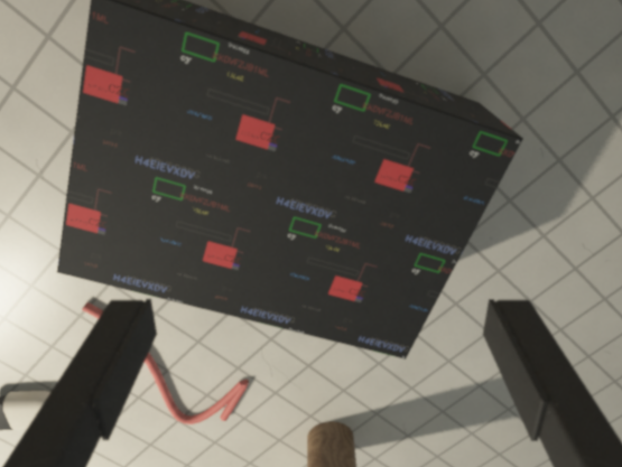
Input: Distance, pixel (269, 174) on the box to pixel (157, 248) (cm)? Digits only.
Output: 5.9
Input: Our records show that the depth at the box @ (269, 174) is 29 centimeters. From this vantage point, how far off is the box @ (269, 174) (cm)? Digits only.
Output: 29
